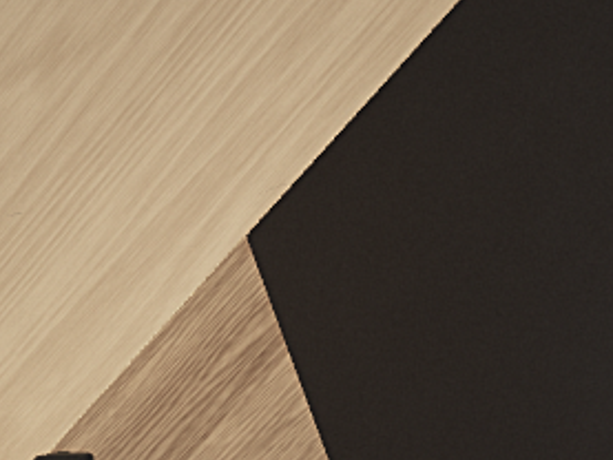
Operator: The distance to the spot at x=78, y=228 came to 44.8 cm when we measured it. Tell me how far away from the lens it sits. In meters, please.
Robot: 0.448 meters
